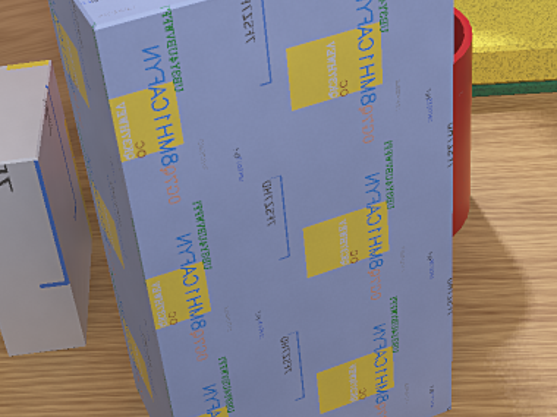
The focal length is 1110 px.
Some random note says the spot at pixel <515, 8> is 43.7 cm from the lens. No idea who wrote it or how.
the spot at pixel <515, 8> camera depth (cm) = 54.8
